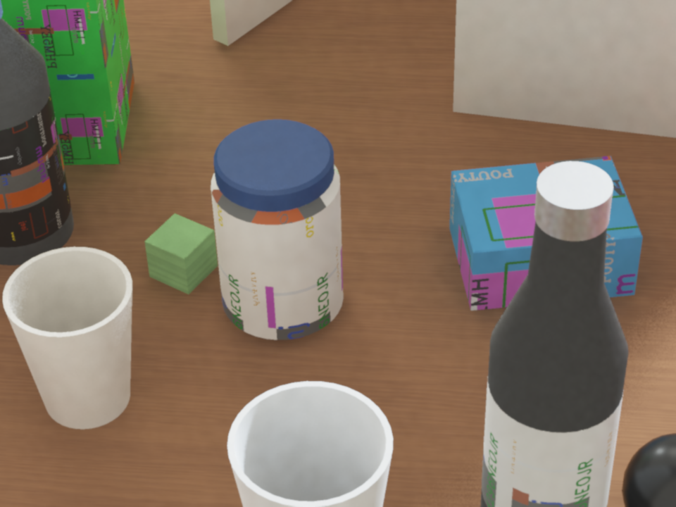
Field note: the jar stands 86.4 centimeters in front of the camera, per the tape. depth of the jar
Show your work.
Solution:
Depth ≈ 86.4 cm, as given
Answer: 86.4 cm
